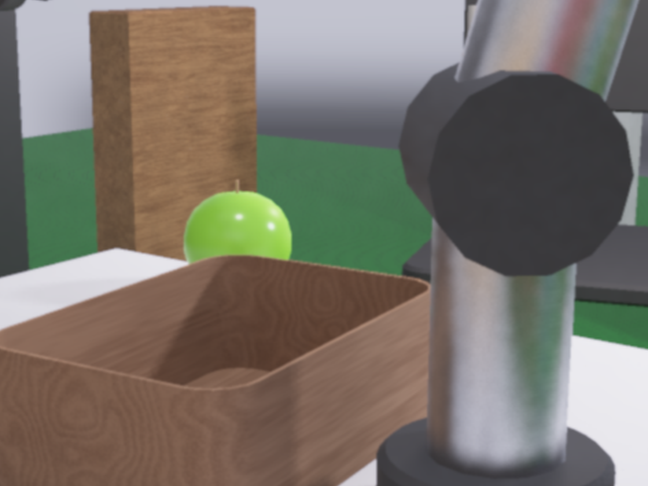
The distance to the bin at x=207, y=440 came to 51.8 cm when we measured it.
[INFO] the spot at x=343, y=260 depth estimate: 377 cm
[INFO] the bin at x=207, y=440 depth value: 51.8 cm
